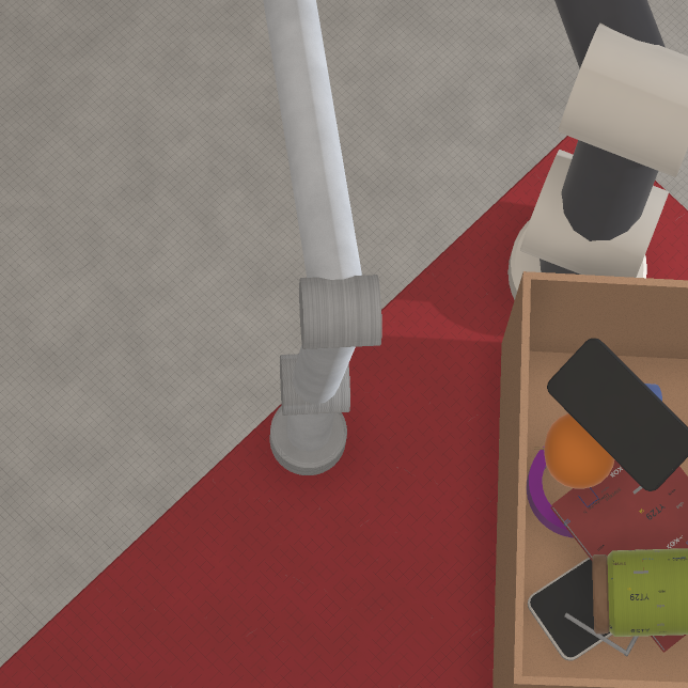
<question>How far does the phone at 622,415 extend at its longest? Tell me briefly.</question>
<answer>Around 15 centimeters long.</answer>
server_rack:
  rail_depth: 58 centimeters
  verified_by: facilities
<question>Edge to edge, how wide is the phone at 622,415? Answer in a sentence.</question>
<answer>I'd put it at 7 centimeters.</answer>
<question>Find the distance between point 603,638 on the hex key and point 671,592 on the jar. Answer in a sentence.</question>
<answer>The distance is about 13 centimeters.</answer>
